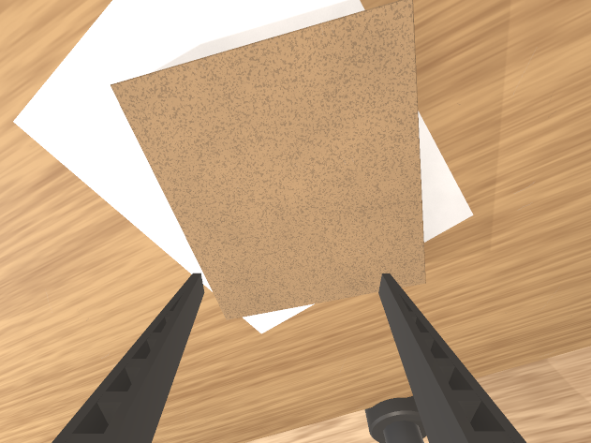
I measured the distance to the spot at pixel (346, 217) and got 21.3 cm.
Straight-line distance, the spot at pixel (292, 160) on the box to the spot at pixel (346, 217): 5.8 cm.
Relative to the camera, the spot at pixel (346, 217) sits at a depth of 21.3 cm.
